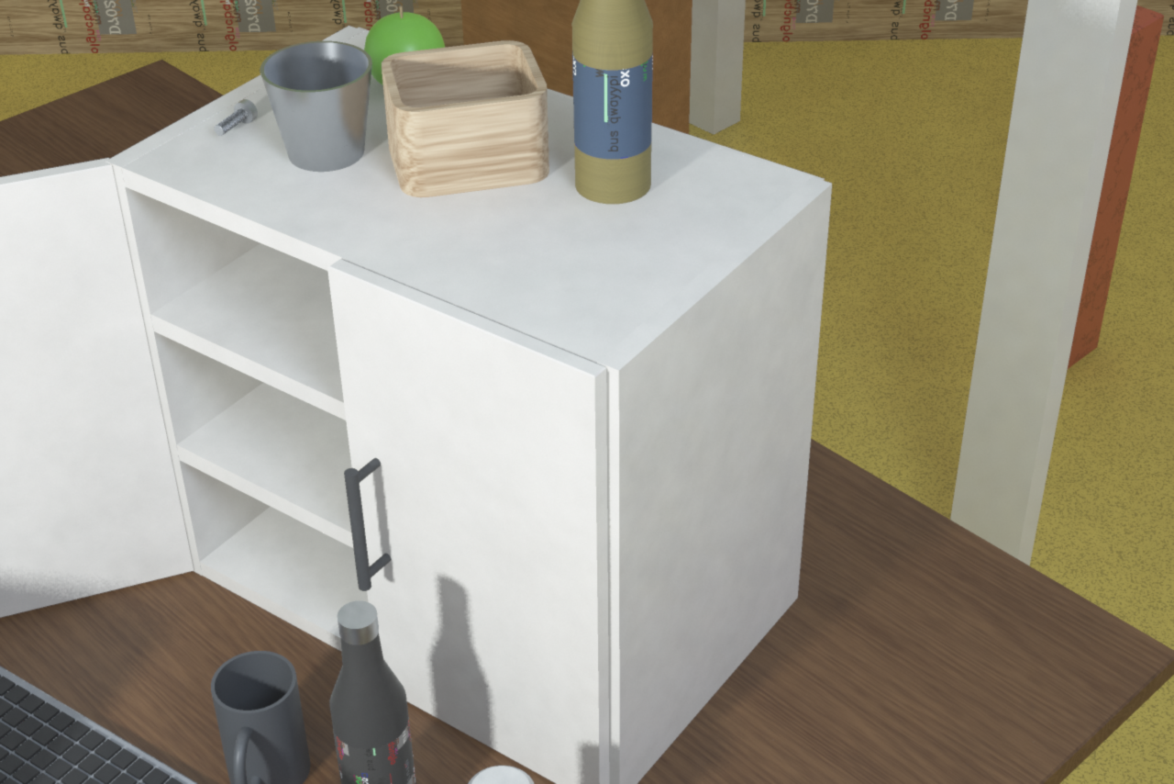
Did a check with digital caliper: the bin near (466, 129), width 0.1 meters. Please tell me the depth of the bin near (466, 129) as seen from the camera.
Depth: 1.09 meters.
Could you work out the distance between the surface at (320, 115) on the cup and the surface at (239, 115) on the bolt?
I get 0.1 meters.
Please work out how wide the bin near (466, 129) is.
0.1 meters wide.
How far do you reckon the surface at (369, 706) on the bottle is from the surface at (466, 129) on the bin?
It comes to 0.36 meters.
